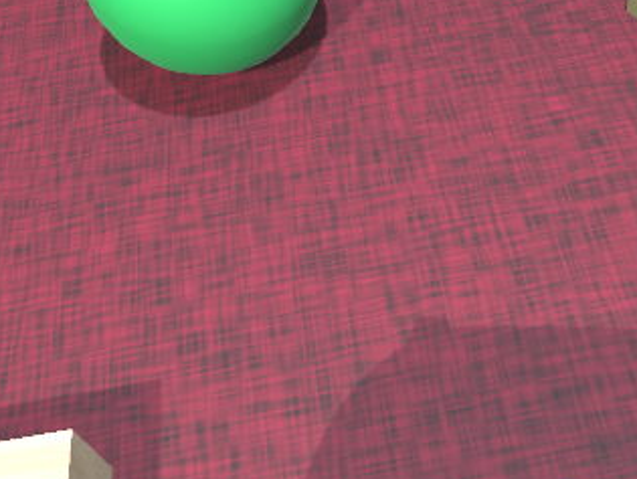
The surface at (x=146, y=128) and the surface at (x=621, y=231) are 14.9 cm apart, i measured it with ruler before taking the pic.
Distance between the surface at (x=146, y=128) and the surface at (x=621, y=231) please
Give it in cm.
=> 14.9 cm
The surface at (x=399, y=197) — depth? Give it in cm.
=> About 25.9 cm
